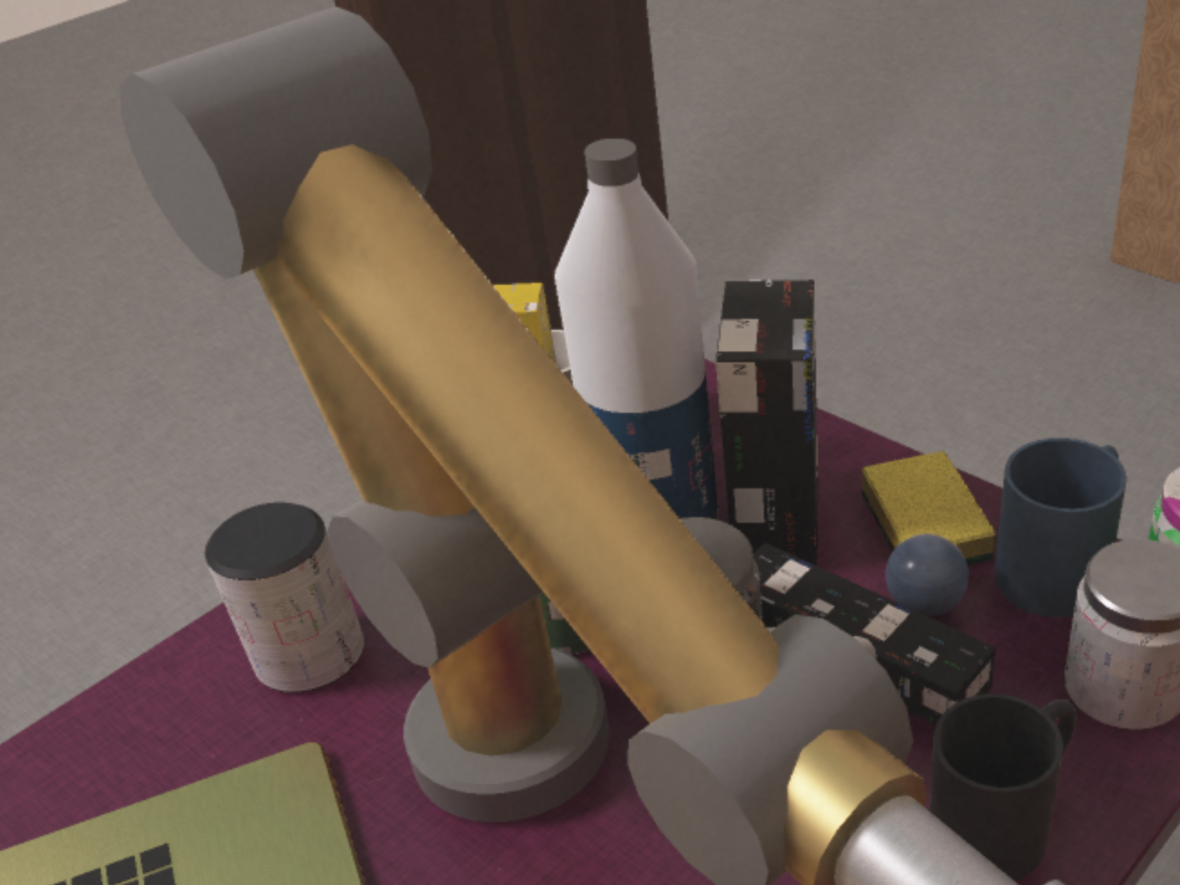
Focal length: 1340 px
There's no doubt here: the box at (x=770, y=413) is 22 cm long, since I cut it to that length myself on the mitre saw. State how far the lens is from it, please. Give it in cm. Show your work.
Actual size ≈ 22.0 cm (as stated)
Edges: (764, 282), (769, 543)
Apparent size = √((769 - 764)² + (543 - 282)²) = 261 px
Distance = focal length · actual size / apparent size = 1340 · 22.0 / 261 = 113.0 cm
